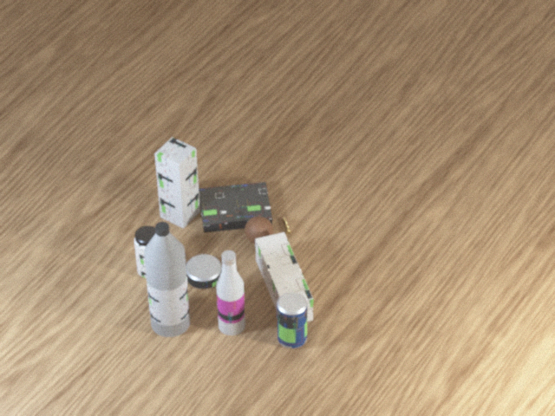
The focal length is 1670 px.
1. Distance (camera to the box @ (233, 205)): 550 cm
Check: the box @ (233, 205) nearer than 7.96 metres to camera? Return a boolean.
True
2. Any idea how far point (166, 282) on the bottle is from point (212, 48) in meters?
1.41
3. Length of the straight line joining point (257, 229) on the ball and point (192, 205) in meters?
0.25
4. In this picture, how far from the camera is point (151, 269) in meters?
4.96
